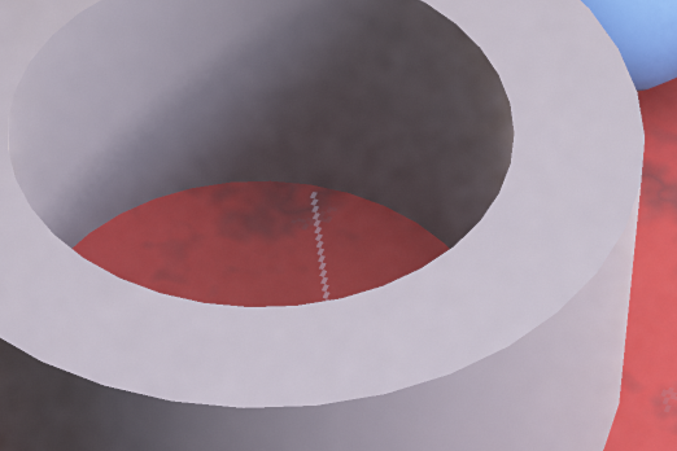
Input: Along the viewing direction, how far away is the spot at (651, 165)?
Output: The depth of the spot at (651, 165) is 62.9 centimetres.
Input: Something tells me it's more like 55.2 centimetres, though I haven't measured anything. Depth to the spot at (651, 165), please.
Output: The camera sees the spot at (651, 165) at a depth of 62.9 centimetres.
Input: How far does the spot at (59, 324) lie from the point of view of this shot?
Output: The range from the camera to the spot at (59, 324) is 53.4 centimetres.
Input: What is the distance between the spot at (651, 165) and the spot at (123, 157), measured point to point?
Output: The 3D distance between the spot at (651, 165) and the spot at (123, 157) comes to 8.9 centimetres.
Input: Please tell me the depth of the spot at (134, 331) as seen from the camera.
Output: The depth of the spot at (134, 331) is 53.3 centimetres.
